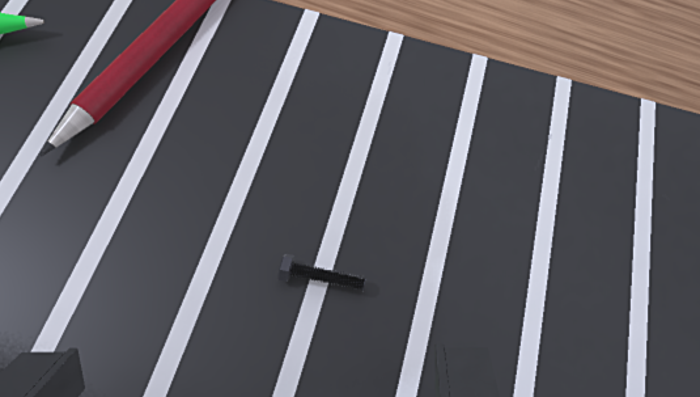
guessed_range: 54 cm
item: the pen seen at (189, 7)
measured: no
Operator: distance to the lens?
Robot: approx. 18.7 cm
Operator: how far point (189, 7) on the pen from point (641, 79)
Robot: approx. 15.1 cm
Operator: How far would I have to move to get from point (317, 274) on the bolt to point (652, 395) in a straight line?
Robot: approx. 9.2 cm
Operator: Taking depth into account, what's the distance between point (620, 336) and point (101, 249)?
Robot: approx. 13.9 cm
